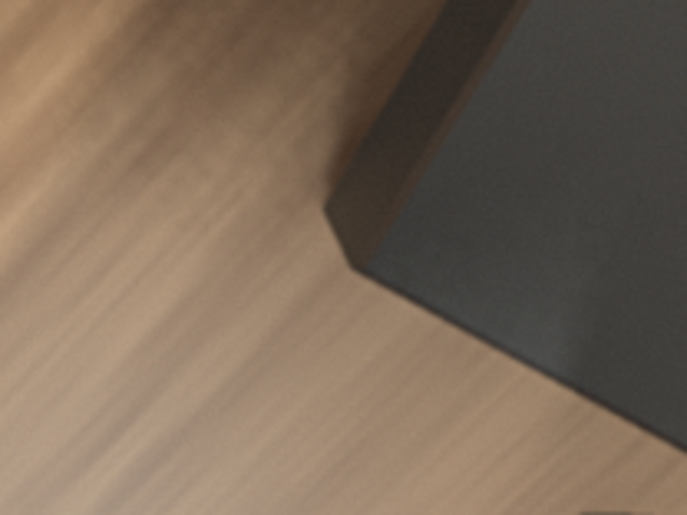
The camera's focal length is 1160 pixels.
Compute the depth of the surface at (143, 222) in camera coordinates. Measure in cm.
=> 12.6 cm
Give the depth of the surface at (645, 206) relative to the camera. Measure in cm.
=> 10.3 cm
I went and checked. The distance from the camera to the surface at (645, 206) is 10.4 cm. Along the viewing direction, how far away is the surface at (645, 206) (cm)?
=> 10.4 cm
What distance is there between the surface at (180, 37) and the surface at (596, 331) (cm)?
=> 5.1 cm
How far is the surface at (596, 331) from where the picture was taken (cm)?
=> 10.6 cm
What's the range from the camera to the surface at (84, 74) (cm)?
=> 12.3 cm
